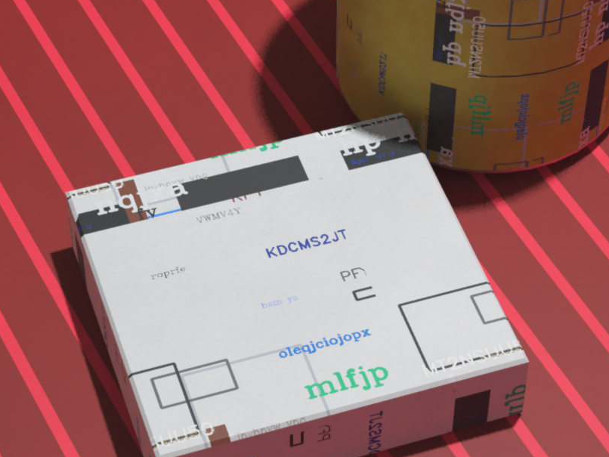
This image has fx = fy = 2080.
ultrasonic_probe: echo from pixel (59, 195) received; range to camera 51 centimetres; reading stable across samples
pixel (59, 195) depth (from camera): 51 centimetres
